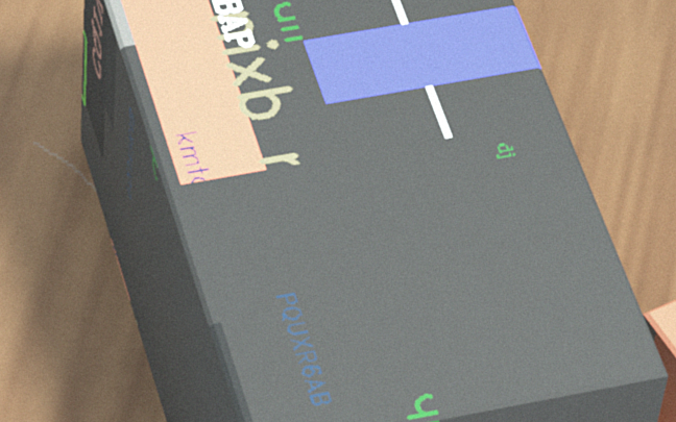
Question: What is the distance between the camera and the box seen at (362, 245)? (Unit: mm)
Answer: 684

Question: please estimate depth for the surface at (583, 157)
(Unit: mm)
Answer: 784

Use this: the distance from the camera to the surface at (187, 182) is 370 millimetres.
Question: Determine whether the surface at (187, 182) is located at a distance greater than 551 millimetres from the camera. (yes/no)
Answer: no

